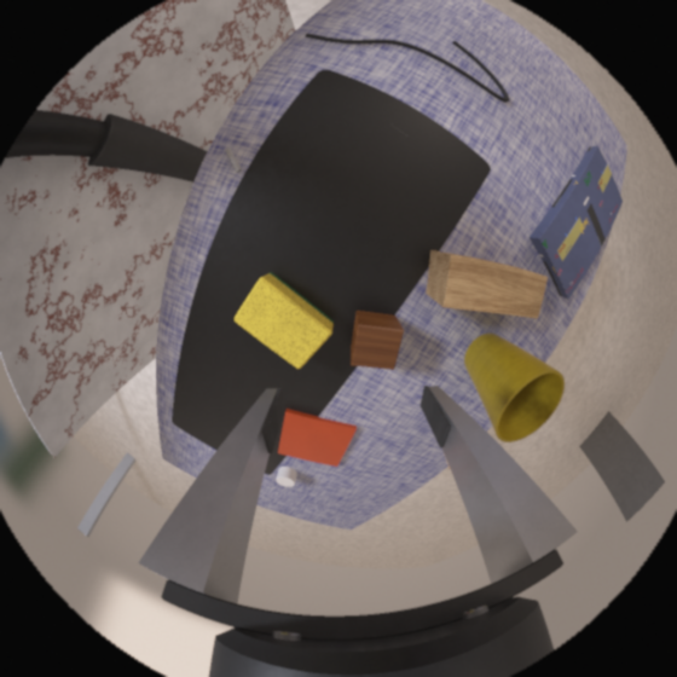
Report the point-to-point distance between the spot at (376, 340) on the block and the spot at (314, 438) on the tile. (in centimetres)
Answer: Approximately 19.2cm
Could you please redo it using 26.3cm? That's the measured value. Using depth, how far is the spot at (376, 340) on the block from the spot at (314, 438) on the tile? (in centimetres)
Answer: 26.3cm
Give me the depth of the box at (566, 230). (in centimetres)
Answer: Approximately 22.8cm
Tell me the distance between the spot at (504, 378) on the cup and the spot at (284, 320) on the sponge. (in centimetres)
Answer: Approximately 29.1cm
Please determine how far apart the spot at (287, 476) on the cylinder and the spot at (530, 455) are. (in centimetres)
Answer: Approximately 302.8cm
